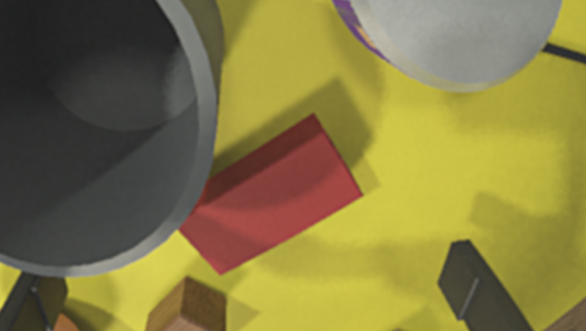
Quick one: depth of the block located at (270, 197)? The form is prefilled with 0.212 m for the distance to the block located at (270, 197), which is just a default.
about 0.15 m
